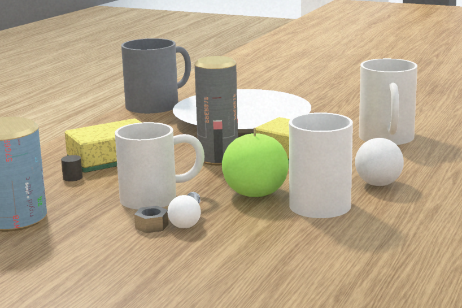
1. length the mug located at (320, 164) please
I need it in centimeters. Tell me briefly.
Along its longest axis, the mug located at (320, 164) measures 12.2 cm.
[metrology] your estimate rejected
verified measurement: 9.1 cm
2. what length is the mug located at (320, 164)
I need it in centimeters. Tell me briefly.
Along its longest axis, the mug located at (320, 164) measures 9.1 cm.
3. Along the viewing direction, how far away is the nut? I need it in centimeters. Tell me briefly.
The depth of the nut is 70.9 cm.
